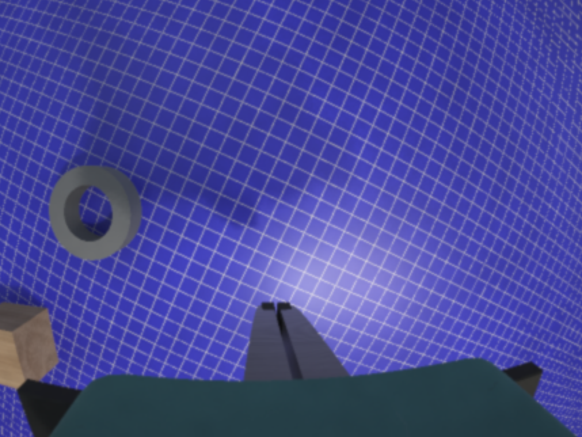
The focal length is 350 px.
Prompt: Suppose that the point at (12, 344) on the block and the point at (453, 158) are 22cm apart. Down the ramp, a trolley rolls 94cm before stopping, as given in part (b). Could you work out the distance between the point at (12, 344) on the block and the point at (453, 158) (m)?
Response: 0.22 meters.

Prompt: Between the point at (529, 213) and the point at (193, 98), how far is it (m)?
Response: 0.182 meters.

